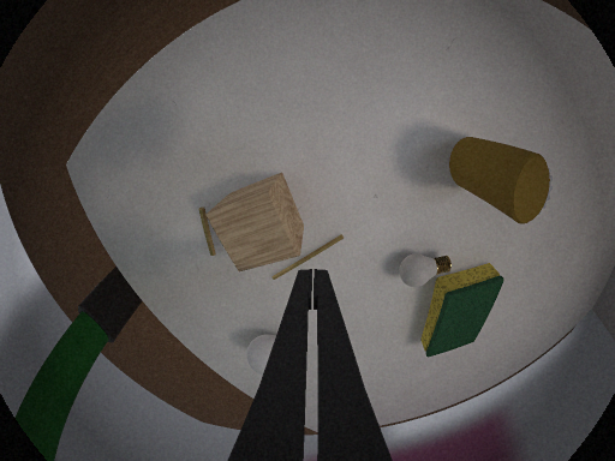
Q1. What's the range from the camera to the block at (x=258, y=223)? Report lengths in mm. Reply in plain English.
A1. The block at (x=258, y=223) is at a depth of 93 millimetres.

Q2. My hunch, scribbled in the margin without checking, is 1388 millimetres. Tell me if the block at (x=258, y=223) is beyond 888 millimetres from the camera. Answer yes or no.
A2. no

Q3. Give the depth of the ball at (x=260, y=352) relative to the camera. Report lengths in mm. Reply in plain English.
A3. In camera coordinates, the ball at (x=260, y=352) has a depth of 155 millimetres.

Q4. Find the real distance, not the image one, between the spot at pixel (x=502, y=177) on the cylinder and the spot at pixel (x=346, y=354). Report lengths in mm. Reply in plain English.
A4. Going straight from the spot at pixel (x=502, y=177) on the cylinder to the spot at pixel (x=346, y=354) covers 93 millimetres.

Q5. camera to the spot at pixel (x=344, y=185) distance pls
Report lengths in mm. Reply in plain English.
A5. The camera is separated from the spot at pixel (x=344, y=185) by 119 millimetres.

